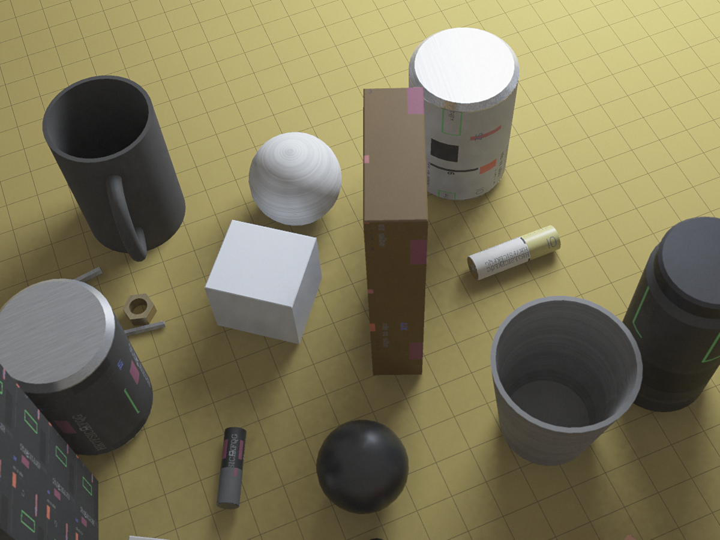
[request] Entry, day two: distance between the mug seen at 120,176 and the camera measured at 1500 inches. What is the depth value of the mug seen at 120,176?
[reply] It looks closer to 25.3 inches, so I'd double-check that 1500 inches.
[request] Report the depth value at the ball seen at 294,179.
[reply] Around 26.6 inches.
